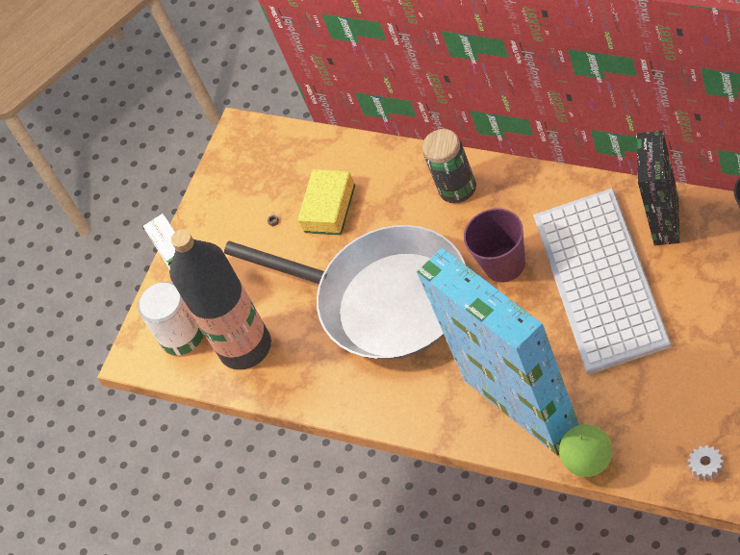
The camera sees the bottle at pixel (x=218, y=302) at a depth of 3.2 meters.
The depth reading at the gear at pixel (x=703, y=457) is 3 meters.
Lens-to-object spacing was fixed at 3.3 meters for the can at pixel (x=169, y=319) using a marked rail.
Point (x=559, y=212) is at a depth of 3.3 meters.
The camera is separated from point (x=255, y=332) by 3.3 meters.
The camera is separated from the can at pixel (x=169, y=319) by 3.3 meters.
